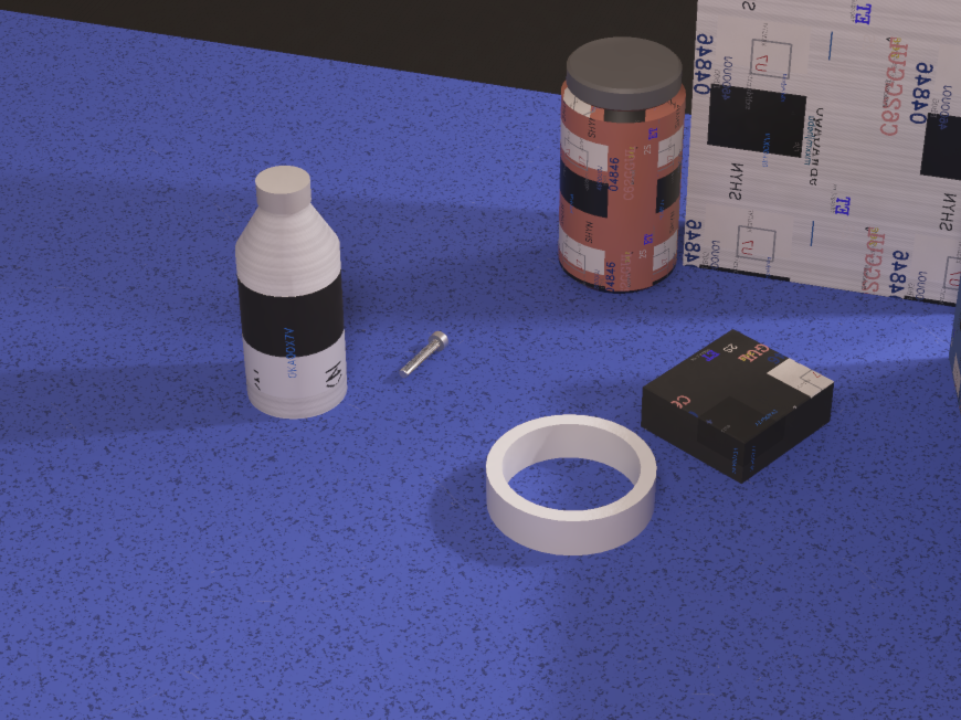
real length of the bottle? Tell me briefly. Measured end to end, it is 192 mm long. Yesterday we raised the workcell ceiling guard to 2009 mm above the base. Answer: The true length of the bottle, not its pixel size, is 192 mm.
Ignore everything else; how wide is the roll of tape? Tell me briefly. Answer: The roll of tape measures 117 mm across.
